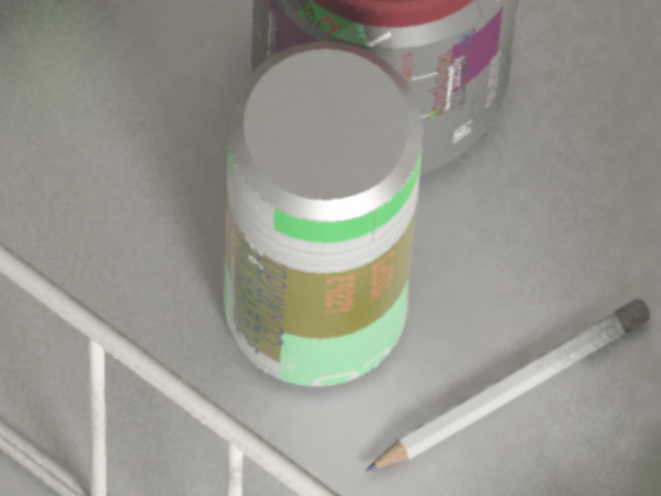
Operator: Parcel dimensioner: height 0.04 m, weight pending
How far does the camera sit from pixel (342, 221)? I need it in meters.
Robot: The camera is 2 m from pixel (342, 221).
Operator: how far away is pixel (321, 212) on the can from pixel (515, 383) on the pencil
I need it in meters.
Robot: Roughly 0.14 m.
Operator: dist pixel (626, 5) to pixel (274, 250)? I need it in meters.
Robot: Looks like 0.19 m.
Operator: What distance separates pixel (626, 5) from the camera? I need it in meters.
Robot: Looks like 2.17 m.
